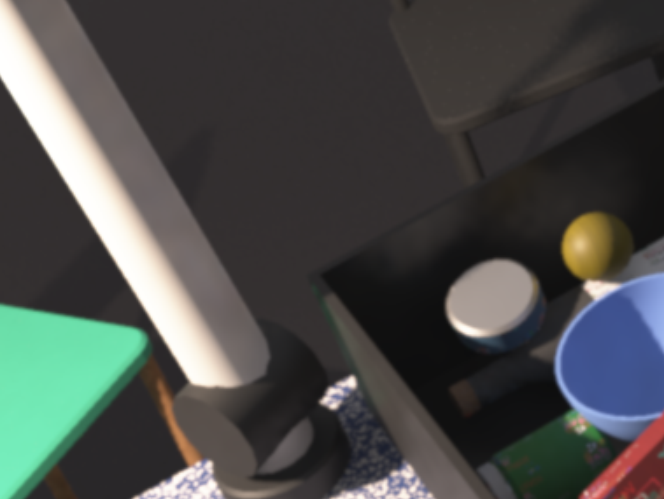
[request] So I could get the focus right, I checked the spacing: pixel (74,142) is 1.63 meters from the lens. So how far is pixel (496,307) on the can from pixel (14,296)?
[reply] 2.25 meters
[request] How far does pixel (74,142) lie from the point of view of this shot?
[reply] 1.63 meters
